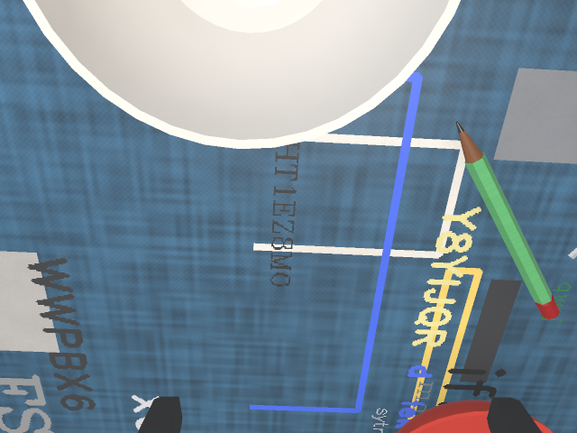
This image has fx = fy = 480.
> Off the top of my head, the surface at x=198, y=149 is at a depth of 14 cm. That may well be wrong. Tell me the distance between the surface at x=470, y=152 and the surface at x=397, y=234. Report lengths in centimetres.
4.8
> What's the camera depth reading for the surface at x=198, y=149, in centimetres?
19.4
